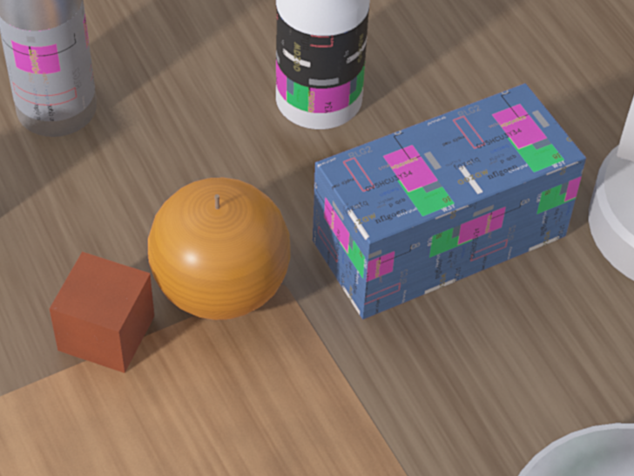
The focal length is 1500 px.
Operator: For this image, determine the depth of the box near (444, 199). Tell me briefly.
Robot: 0.844 m or so.
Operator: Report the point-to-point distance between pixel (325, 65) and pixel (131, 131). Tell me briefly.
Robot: It's about 0.136 m.
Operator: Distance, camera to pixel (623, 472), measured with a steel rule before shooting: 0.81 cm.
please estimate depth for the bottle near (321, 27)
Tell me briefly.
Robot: Looks like 0.9 m.
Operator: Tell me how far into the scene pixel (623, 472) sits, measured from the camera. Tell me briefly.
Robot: That 0.81 cm doesn't fit this picture. I'd estimate 0.813 m.
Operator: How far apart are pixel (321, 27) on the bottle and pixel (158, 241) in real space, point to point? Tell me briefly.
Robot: It's about 0.168 m.
